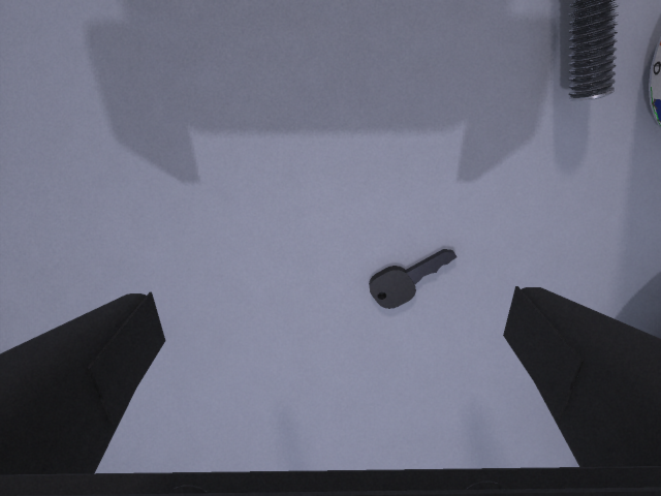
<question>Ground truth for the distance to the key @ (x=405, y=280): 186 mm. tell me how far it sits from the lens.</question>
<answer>186 mm</answer>
